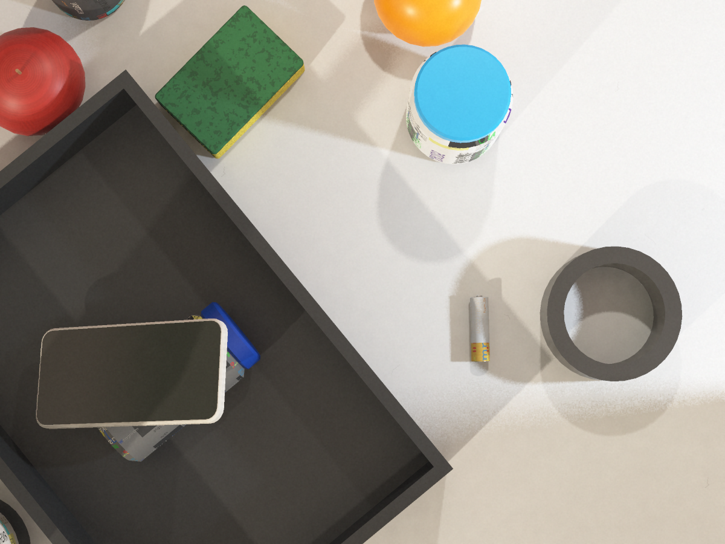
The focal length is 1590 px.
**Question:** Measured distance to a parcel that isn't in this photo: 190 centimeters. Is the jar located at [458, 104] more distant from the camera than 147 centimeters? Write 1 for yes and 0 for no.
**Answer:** 0

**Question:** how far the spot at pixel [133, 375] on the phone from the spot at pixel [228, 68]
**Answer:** approx. 24.6 centimeters

